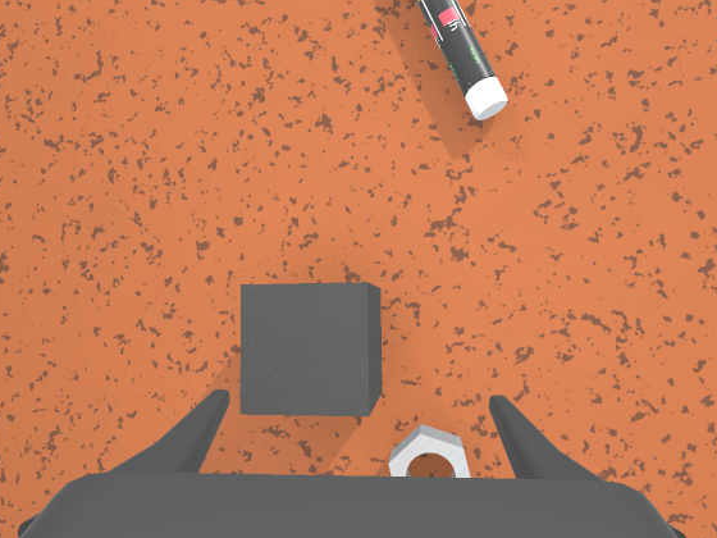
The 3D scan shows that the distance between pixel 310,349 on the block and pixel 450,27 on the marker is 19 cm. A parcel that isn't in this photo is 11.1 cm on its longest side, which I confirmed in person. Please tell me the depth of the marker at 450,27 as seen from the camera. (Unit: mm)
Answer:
248 mm.
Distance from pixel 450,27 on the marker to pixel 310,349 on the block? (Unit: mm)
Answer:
190 mm.
